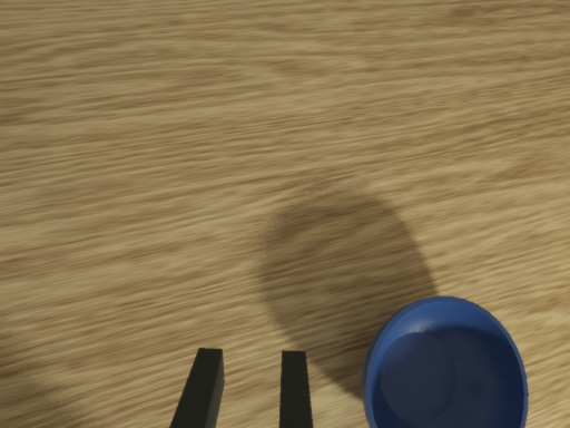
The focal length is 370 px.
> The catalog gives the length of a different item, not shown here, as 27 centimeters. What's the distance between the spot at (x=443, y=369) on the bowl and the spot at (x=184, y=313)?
16.8 centimeters.
